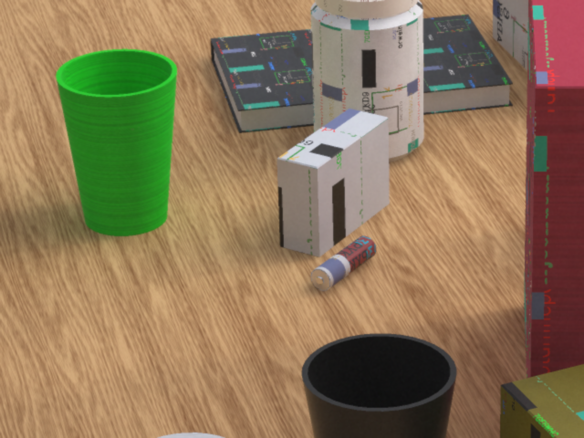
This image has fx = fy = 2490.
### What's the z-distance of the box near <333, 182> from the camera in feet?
5ft

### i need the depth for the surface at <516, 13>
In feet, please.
6ft

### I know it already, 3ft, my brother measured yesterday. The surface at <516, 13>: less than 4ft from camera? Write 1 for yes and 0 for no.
1

